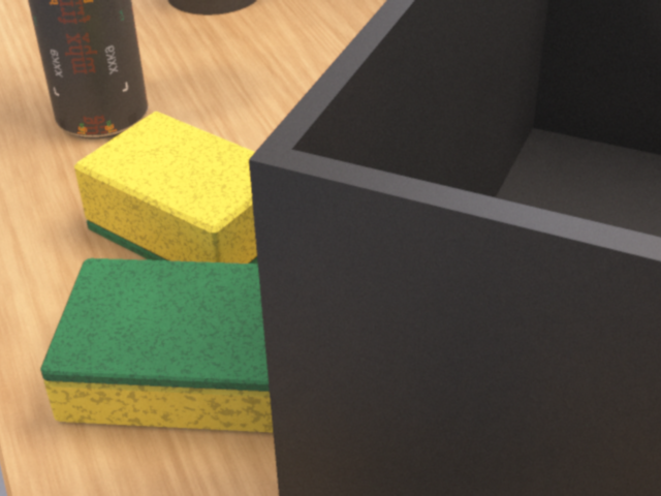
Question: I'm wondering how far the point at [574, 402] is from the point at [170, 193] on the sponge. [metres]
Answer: 0.252 m

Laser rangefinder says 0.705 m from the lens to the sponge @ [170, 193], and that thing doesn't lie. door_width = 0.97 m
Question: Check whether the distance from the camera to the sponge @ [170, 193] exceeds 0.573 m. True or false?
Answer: true

